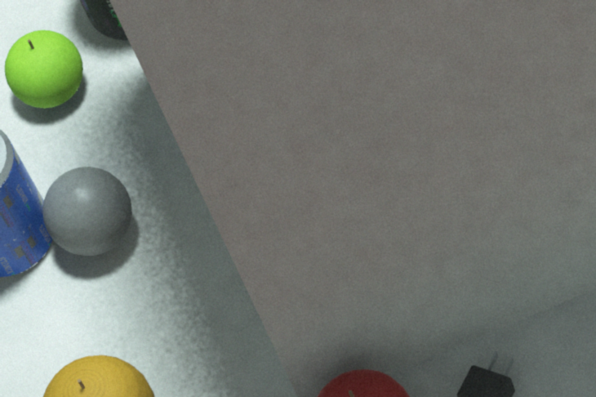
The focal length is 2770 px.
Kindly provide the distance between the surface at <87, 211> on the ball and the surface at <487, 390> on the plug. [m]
0.33 metres.
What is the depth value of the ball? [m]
2.04 metres.
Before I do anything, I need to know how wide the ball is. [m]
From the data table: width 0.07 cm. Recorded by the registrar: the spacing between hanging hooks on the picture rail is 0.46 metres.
Roughly 0.07 metres. The 0.07 cm figure must have the wrong number or unit.
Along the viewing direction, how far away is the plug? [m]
1.94 metres.
